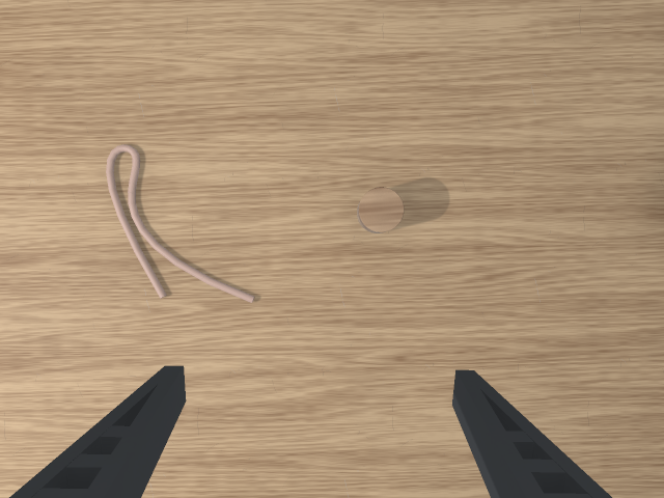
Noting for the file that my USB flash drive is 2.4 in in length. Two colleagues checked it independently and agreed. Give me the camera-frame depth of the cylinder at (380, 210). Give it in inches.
15.5 in
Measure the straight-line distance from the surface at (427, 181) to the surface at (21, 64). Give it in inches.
15.1 in
